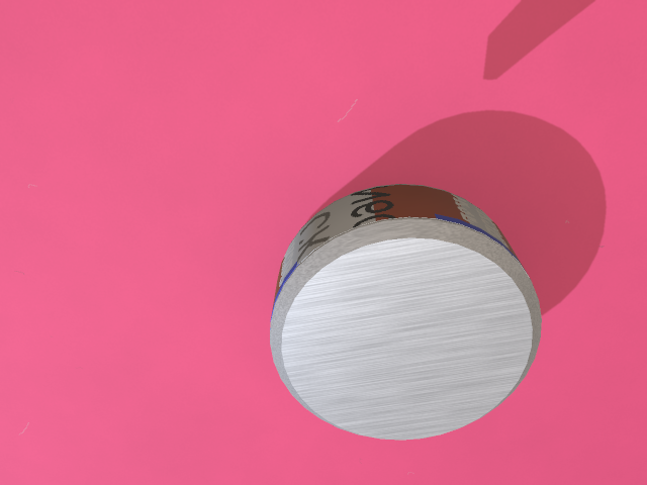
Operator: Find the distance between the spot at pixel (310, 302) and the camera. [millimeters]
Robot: 169 mm
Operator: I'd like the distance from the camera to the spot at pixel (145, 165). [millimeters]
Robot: 187 mm
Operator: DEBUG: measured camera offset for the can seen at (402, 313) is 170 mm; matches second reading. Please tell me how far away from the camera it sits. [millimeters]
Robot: 170 mm
